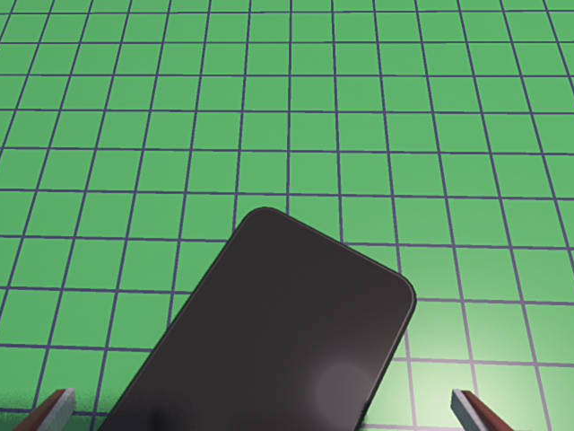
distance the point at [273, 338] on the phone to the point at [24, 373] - 8.7 cm
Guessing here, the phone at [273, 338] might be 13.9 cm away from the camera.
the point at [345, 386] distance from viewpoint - 14.3 cm
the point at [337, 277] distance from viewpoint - 15.8 cm
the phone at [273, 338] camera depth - 14.9 cm
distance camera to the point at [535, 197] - 18.3 cm
